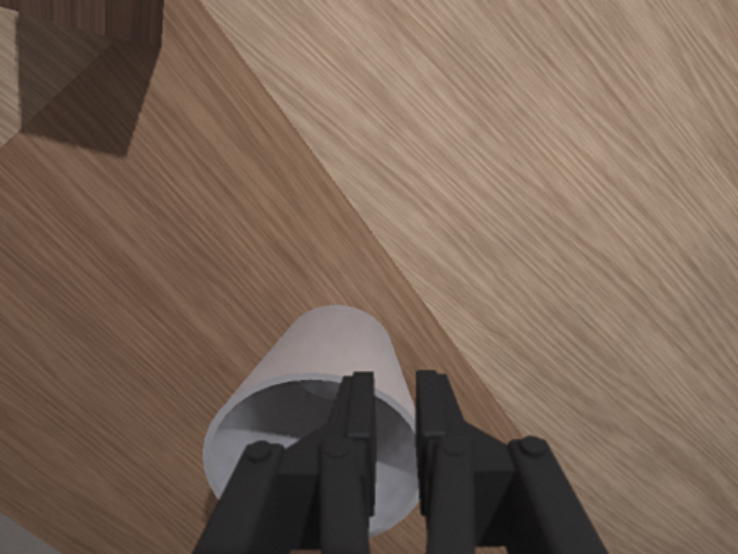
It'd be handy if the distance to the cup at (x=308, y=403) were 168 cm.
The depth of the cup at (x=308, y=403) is 26 cm.
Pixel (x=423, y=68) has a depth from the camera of 20.6 cm.
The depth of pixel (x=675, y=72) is 20.2 cm.
